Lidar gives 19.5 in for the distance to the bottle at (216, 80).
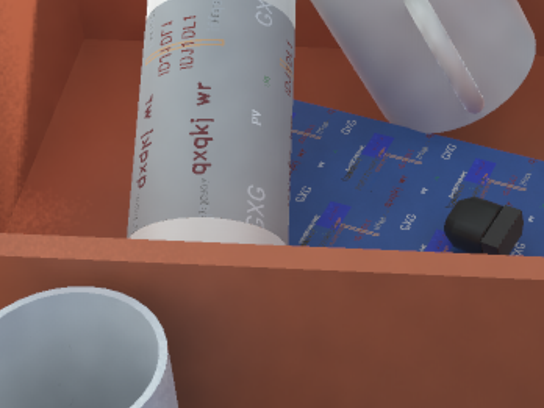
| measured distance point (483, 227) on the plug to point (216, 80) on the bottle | 4.1 in |
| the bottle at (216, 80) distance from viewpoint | 19.5 in |
